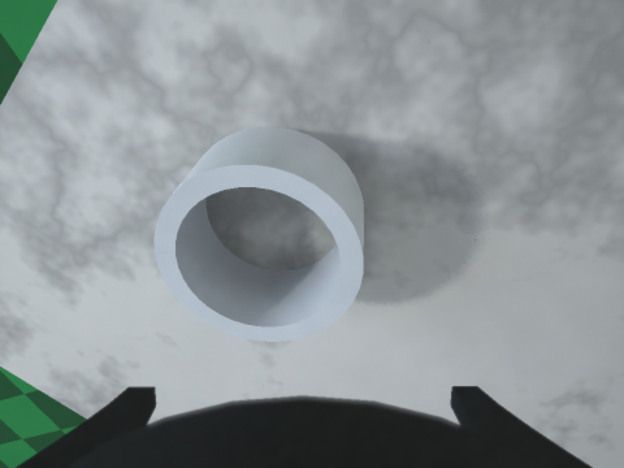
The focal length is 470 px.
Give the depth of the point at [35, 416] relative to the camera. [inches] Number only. 14.6
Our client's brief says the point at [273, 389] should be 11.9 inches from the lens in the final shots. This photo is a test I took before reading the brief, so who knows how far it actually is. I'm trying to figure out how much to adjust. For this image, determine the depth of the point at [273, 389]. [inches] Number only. 12.8
